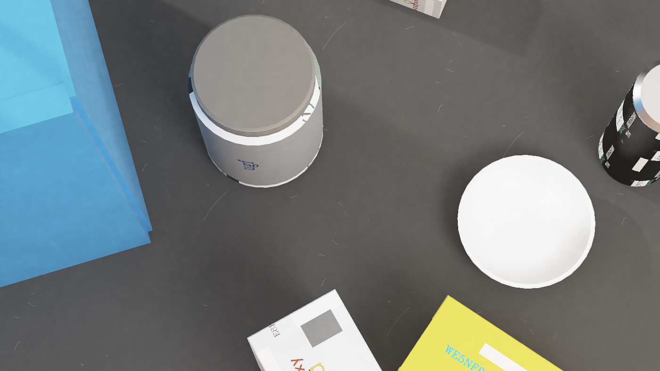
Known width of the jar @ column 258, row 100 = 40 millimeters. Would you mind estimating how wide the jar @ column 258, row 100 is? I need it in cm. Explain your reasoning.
Physical span ≈ 4.0 cm (from the question)
No estimate is needed, so the answer is 4.0 cm.
